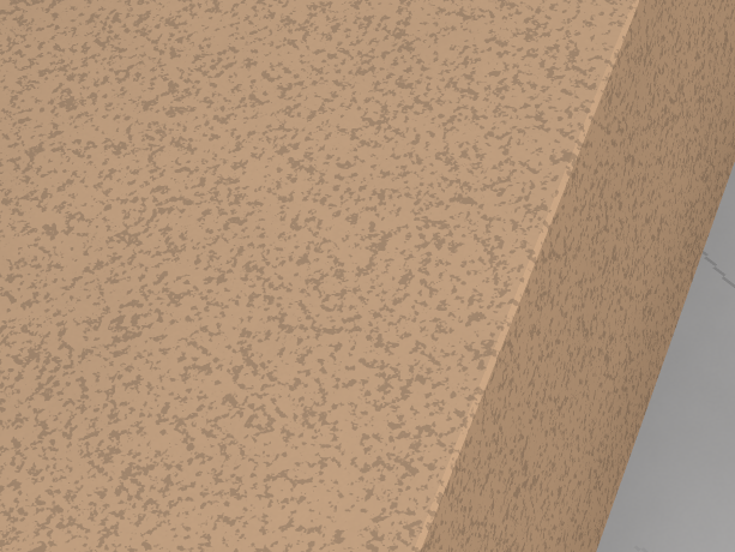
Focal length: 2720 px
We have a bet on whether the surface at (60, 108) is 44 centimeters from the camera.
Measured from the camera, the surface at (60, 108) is 48 centimeters away.
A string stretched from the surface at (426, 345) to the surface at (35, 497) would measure 7 centimeters.
